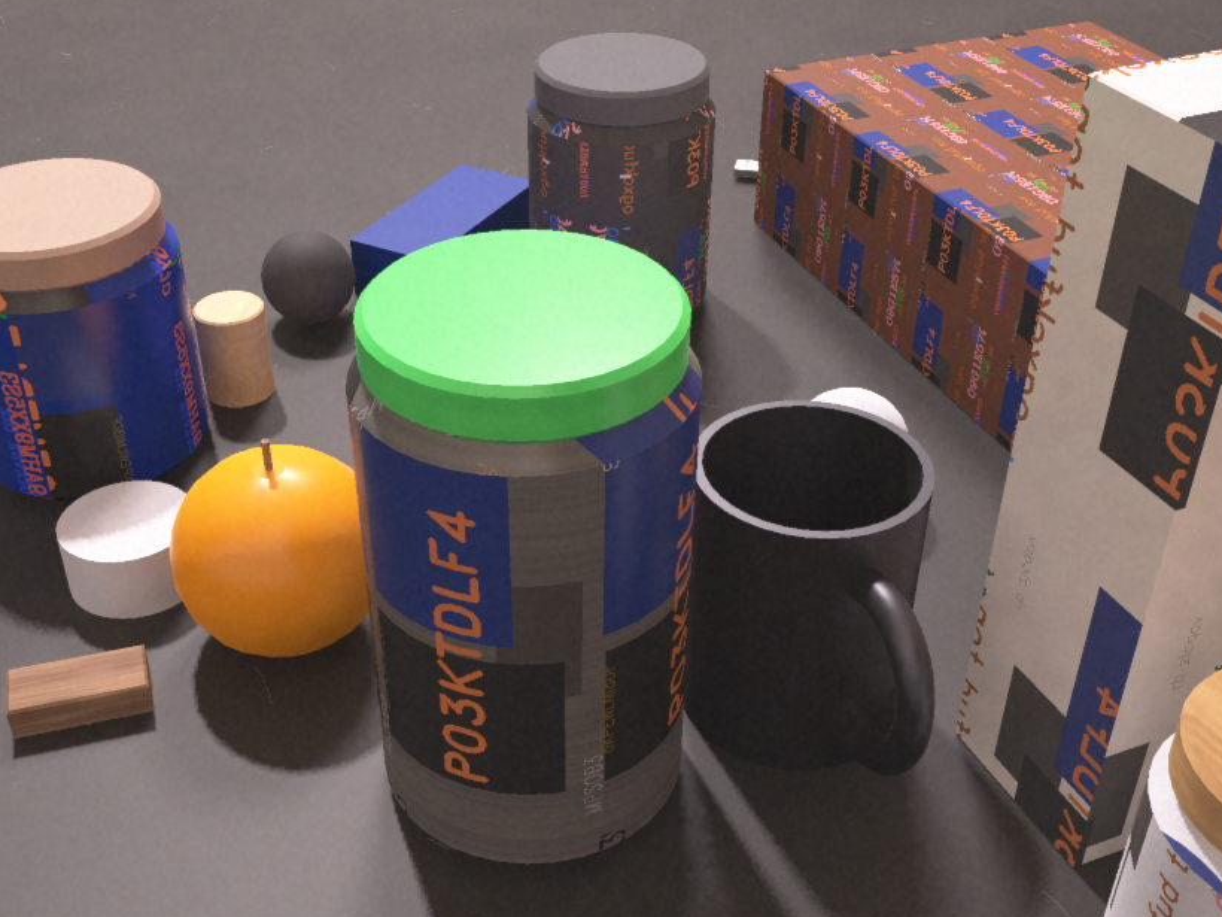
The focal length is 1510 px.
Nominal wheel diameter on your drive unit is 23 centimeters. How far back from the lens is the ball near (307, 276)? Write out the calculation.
True size ~ 3.8 cm
Endpoints: (261, 276), (353, 276)
Apparent size = 353 - 261 = 92 px
Depth = focal length * true size / apparent size = 1510 * 3.8 / 92 = 62.4 cm
